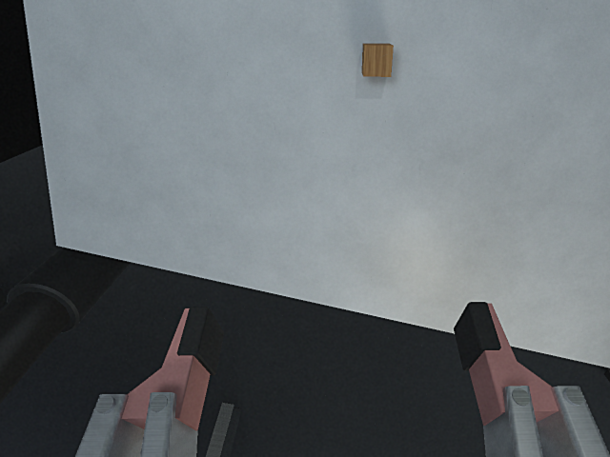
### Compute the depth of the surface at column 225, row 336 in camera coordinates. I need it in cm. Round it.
About 185 cm from the camera.

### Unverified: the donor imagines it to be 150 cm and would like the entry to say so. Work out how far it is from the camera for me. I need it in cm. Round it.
The surface at column 225, row 336 sits about 185 cm away.

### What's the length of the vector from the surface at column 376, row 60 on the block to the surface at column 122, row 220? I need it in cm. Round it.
Roughly 34 cm in a straight line.

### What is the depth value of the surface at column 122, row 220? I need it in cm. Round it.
45 cm, roughly.

